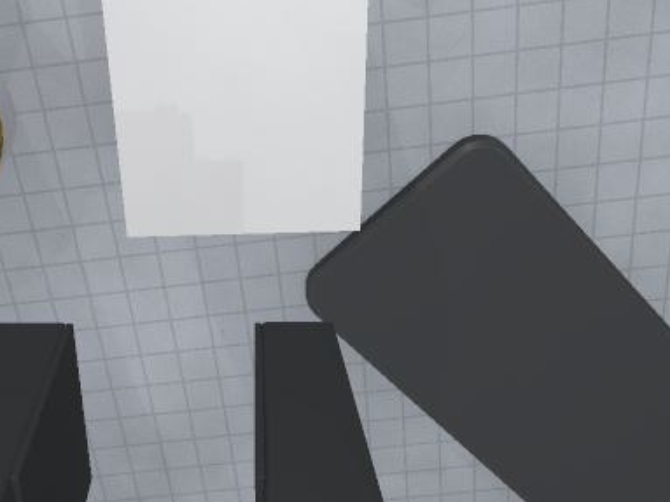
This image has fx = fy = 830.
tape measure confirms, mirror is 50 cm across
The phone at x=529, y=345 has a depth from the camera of 27.8 cm.
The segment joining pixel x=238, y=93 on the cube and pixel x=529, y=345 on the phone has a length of 14.2 cm.
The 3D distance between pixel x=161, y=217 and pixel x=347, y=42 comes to 5.9 cm.
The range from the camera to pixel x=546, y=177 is 26.2 cm.
